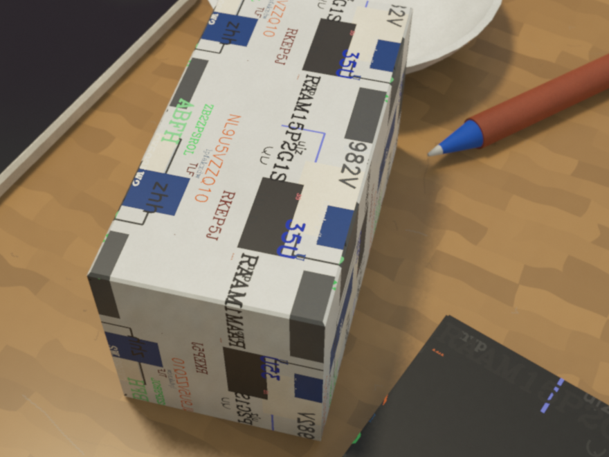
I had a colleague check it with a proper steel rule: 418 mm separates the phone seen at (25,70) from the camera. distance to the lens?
Depth: 418 mm.
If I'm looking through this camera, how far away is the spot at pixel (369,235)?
354 mm from the camera.
